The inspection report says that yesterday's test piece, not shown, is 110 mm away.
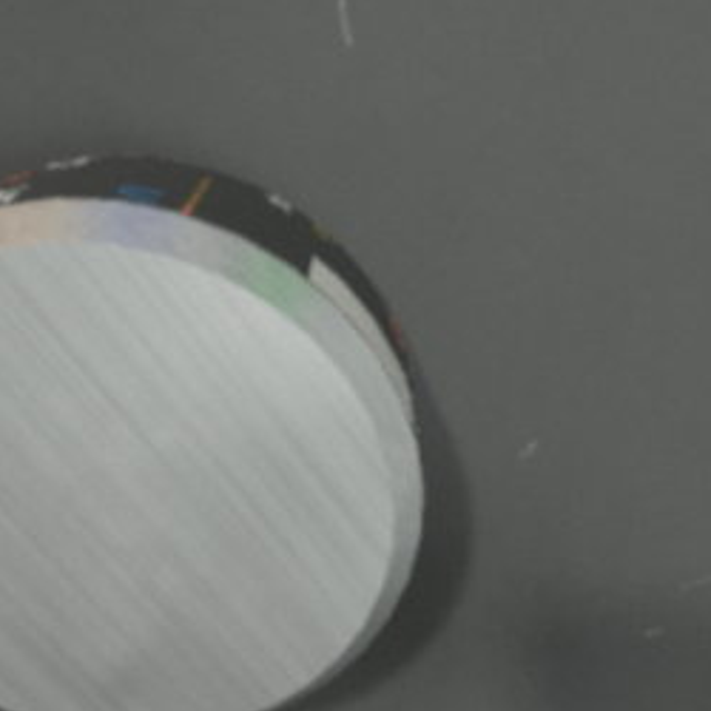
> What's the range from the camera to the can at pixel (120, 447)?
Maybe 127 mm.
